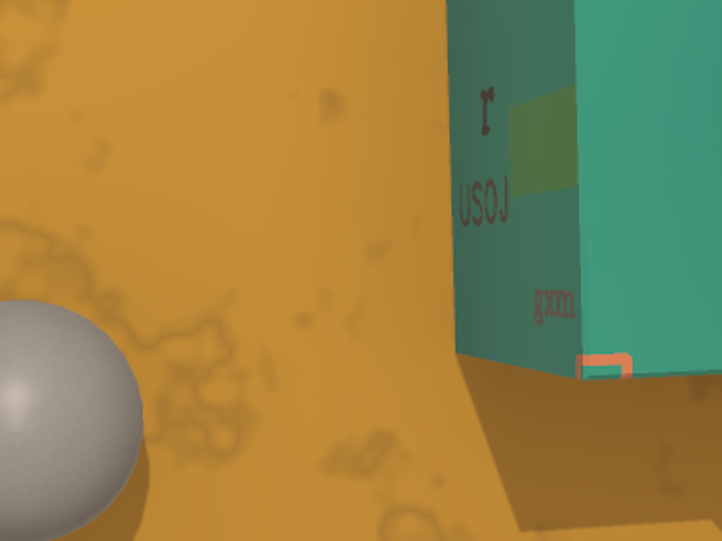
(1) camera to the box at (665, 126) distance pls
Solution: 19 cm
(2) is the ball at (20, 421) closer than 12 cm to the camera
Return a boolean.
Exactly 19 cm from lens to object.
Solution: false
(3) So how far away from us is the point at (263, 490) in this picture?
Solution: 24 cm
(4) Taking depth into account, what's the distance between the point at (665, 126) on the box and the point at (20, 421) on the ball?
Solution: 11 cm
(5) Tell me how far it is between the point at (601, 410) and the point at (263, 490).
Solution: 7 cm
